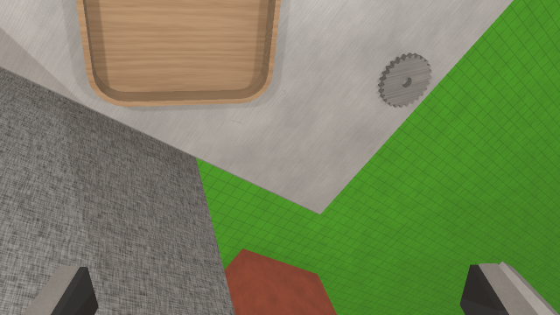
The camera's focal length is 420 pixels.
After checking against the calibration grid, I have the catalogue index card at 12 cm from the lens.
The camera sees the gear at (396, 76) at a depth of 42.4 cm.
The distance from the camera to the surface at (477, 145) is 164 cm.
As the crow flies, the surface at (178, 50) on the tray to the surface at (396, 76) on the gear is 21.7 cm.
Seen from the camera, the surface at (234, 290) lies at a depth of 149.1 cm.
